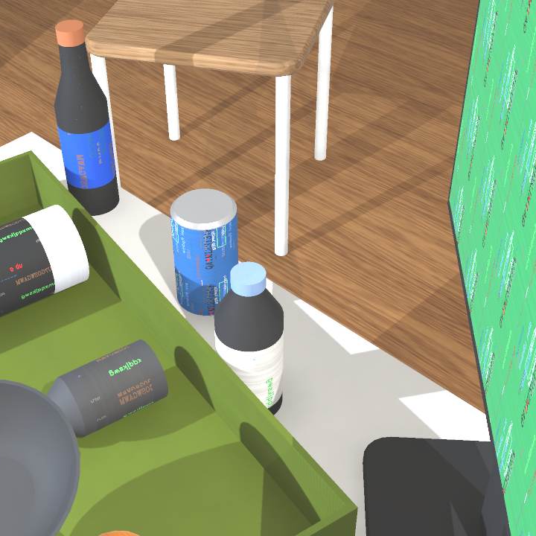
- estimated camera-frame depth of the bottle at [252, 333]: 0.786m
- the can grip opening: 0.064m
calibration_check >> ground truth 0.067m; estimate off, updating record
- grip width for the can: 0.067m
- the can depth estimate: 0.949m
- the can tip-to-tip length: 0.138m
